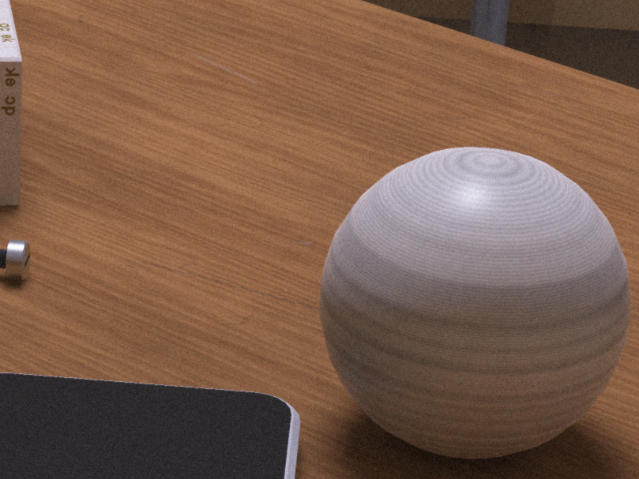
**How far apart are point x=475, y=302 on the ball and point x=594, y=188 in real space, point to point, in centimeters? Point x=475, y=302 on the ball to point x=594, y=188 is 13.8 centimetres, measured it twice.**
13.8

